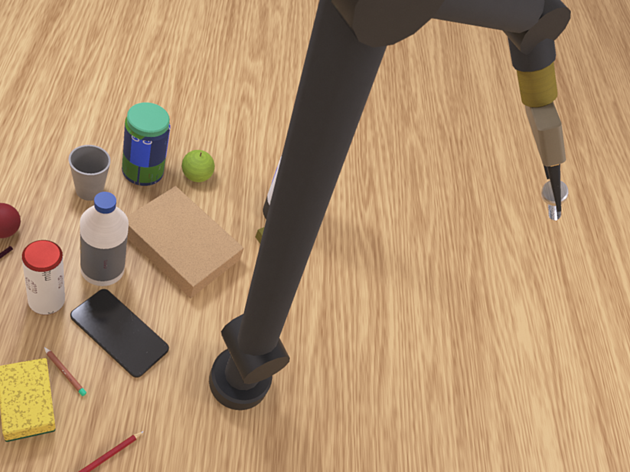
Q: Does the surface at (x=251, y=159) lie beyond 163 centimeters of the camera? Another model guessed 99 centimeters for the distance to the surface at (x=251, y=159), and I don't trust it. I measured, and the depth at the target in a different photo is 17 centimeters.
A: No
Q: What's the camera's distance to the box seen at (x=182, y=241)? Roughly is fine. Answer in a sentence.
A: The box seen at (x=182, y=241) has a depth from the camera of 110 centimeters.
